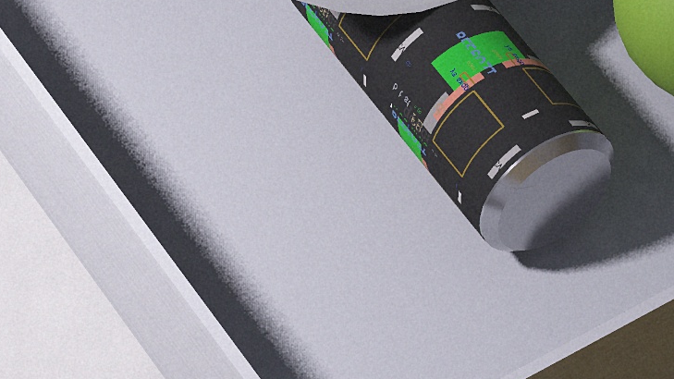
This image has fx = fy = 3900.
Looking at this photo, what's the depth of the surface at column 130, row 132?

About 136 cm.

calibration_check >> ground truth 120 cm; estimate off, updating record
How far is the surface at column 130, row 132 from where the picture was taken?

120 cm.

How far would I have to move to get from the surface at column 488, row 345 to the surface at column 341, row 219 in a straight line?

About 6 cm.

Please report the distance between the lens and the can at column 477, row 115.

About 114 cm.

